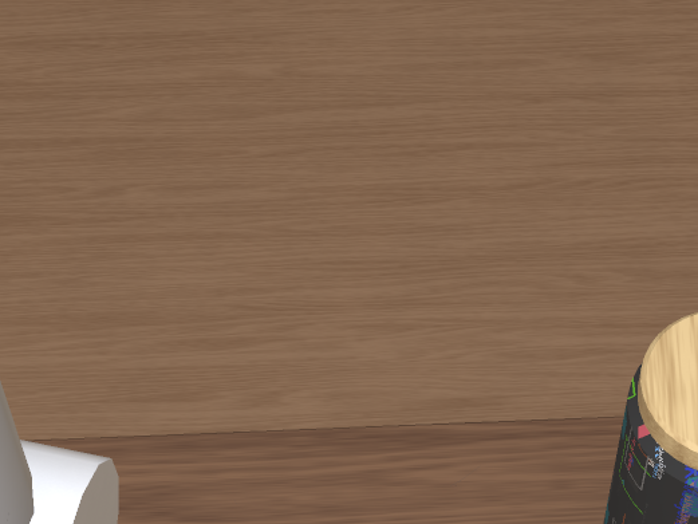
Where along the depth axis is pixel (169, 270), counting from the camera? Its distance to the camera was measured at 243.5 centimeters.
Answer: You said it's 243.5 centimeters.
